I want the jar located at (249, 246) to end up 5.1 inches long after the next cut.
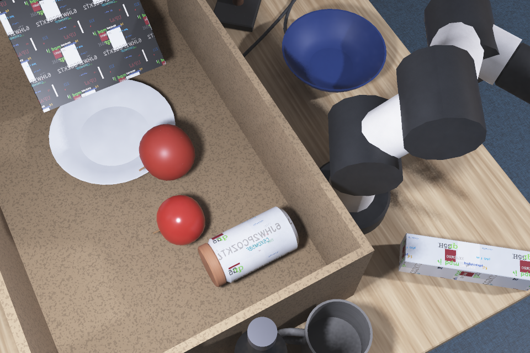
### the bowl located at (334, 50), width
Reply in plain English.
The bowl located at (334, 50) measures 6.7 inches across.

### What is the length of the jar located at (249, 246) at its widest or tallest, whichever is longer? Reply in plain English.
The longest visible dimension of the jar located at (249, 246) is 5.2 inches.

